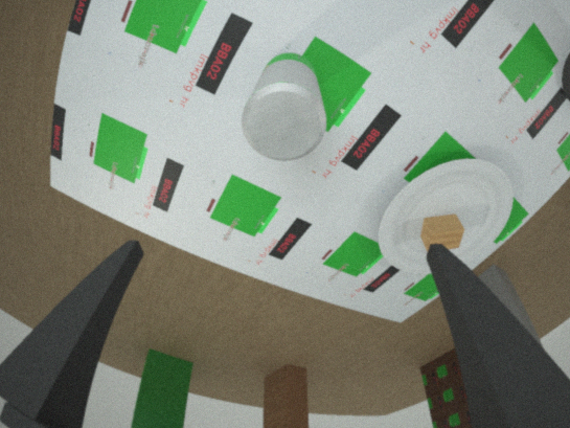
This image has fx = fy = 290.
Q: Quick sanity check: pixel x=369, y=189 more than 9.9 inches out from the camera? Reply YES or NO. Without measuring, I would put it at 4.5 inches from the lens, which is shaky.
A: YES
